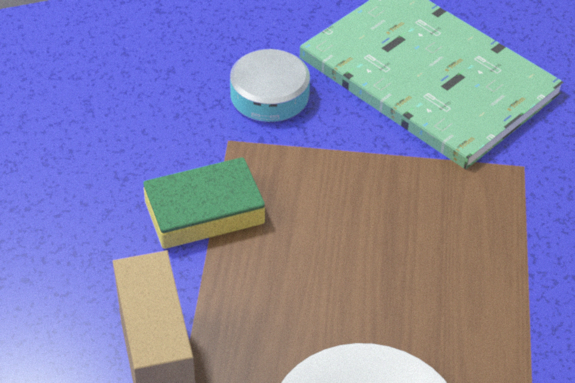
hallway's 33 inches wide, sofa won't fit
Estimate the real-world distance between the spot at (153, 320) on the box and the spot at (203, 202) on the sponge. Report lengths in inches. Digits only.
7.9
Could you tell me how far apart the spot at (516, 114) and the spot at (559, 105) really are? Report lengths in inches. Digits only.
2.6
